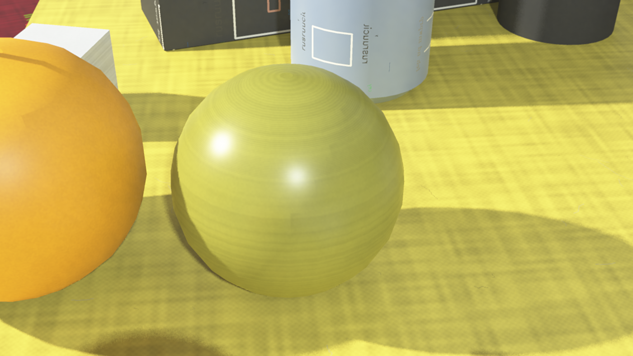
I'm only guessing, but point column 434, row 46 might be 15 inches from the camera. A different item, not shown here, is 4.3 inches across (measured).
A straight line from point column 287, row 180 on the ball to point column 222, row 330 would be 2.2 inches long.
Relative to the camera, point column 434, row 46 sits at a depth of 15.1 inches.
